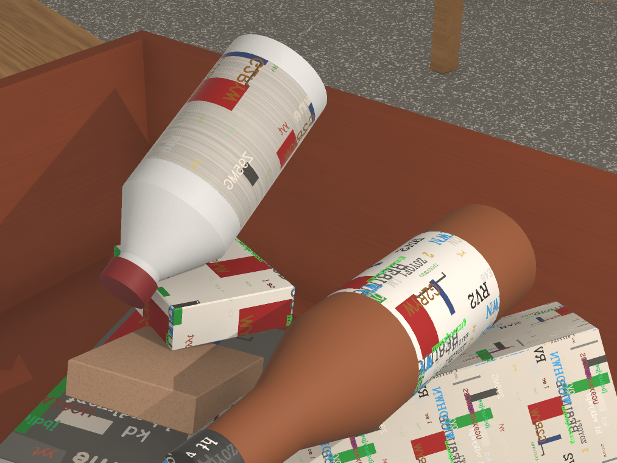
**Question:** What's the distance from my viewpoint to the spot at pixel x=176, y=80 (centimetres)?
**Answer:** Approx. 77.2 cm.

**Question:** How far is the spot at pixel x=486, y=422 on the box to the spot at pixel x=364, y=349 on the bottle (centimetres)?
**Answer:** Approx. 9.3 cm.

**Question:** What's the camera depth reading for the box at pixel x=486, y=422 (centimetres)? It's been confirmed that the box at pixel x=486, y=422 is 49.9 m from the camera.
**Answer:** I think there's been a mix-up: it looks like 49.9 cm, not 49.9 m.

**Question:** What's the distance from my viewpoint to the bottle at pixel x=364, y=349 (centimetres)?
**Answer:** Approx. 44.1 cm.

